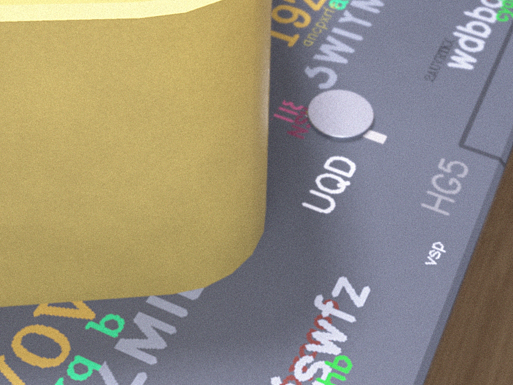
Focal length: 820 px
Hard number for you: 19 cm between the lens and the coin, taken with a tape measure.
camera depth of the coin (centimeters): 19
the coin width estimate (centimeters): 1.5
